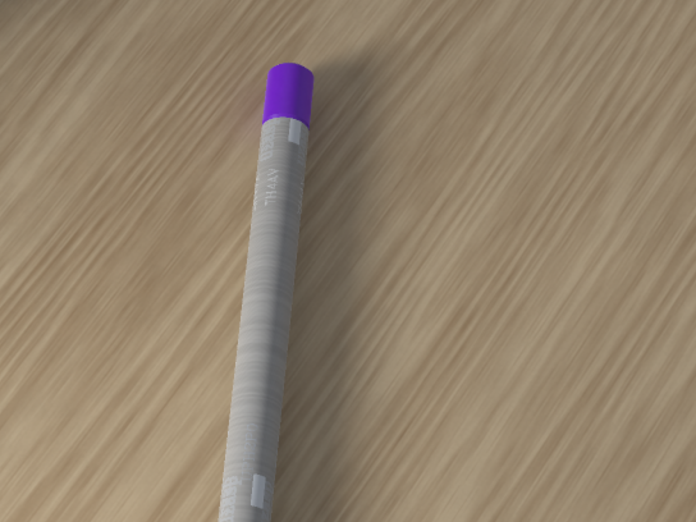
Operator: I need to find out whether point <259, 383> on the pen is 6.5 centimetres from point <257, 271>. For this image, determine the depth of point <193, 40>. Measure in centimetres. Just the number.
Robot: 49.1
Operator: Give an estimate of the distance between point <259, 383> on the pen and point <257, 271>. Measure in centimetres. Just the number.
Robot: 2.6
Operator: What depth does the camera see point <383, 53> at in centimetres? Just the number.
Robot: 49.3
